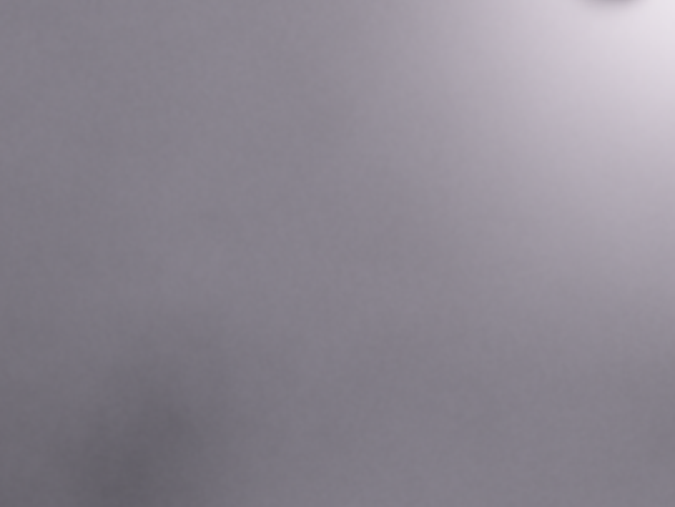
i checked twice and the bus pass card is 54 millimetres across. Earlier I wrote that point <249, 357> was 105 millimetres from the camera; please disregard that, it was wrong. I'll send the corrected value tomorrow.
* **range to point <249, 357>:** 130 millimetres.
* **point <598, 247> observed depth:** 128 millimetres.
